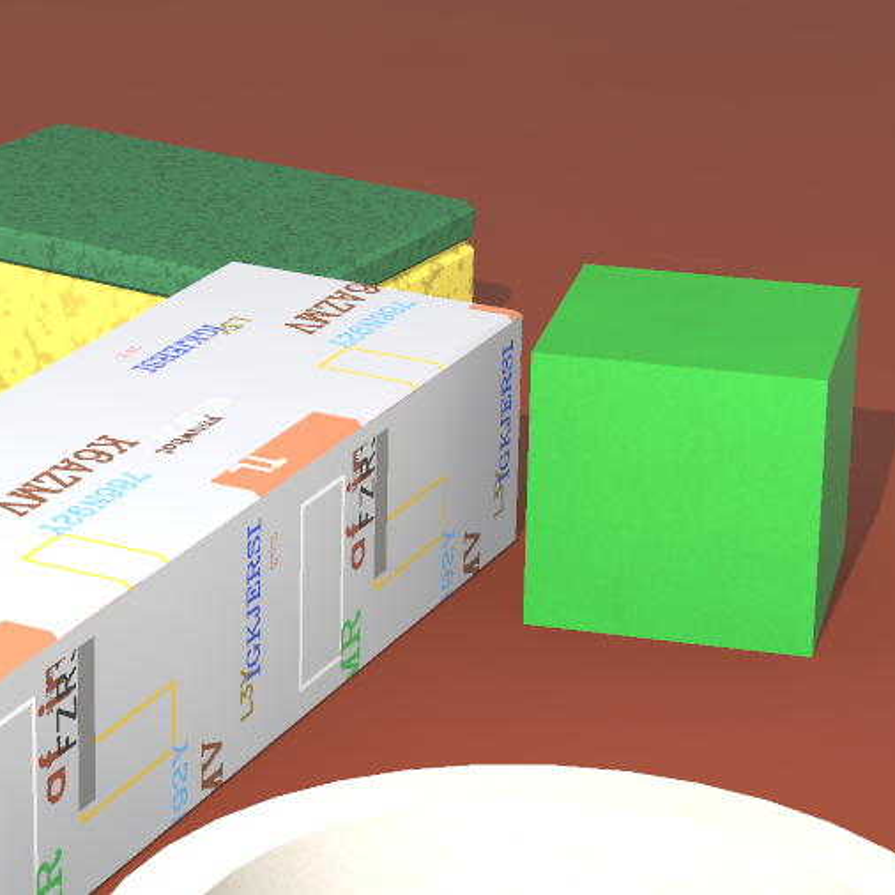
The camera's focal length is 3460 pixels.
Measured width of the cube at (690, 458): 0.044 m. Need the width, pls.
0.044 m
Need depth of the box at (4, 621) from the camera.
approx. 0.386 m
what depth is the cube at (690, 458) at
approx. 0.461 m
